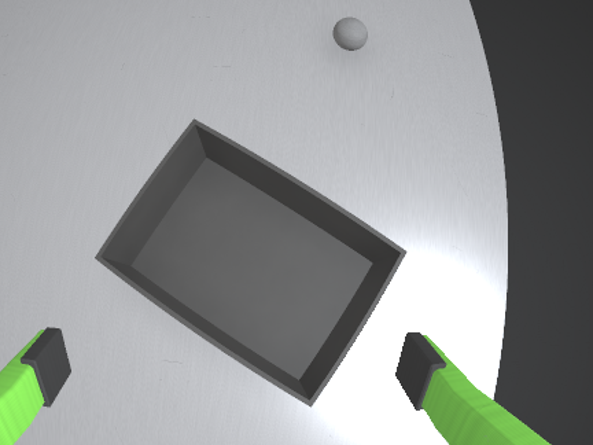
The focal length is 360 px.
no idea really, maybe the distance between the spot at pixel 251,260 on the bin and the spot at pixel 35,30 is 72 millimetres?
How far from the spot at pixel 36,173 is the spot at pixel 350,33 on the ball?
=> 407 millimetres
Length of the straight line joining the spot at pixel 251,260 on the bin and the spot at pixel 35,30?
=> 487 millimetres
